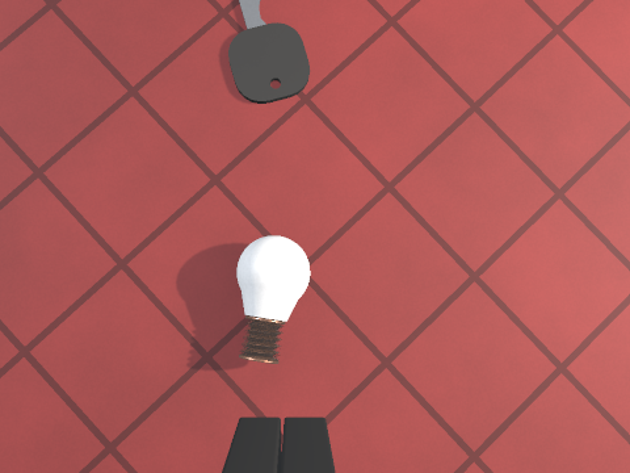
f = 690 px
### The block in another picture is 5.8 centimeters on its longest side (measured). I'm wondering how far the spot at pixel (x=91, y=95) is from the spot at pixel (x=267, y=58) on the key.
6.4 centimeters

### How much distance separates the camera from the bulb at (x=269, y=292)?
22 centimeters

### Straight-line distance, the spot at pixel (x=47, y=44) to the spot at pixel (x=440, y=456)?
20.1 centimeters

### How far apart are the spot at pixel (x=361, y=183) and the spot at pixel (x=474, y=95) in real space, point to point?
5.3 centimeters

